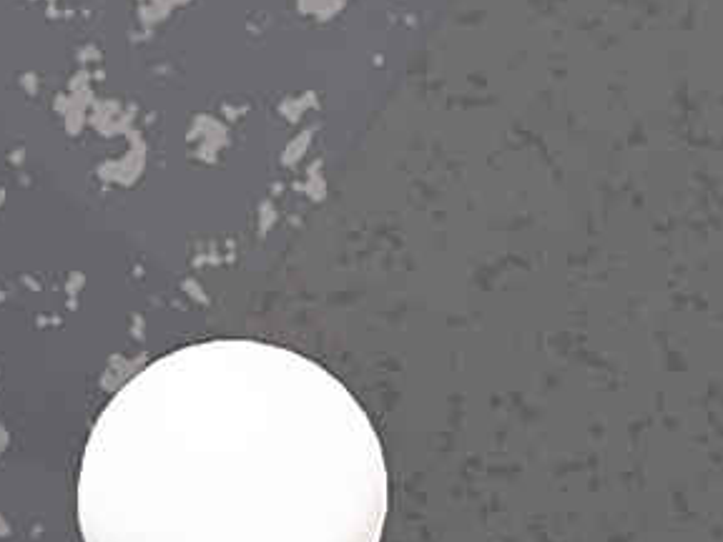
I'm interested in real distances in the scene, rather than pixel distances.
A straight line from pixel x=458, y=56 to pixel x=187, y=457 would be 6.7 cm long.
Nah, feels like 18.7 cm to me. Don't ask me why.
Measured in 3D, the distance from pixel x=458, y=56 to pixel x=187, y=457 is 6.7 cm.
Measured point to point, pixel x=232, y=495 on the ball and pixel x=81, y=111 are 6.4 cm apart.
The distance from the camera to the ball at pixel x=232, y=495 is 16.5 cm.
